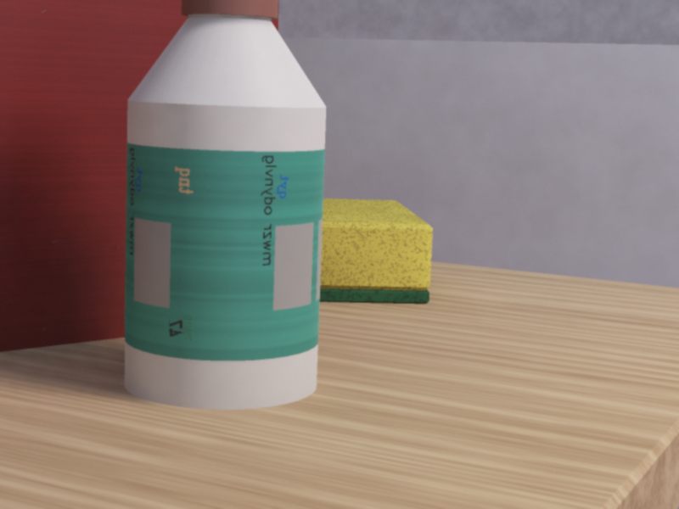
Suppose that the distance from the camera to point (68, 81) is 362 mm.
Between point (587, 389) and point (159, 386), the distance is 122 mm.
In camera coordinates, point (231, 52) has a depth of 302 mm.
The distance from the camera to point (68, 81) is 362 mm.
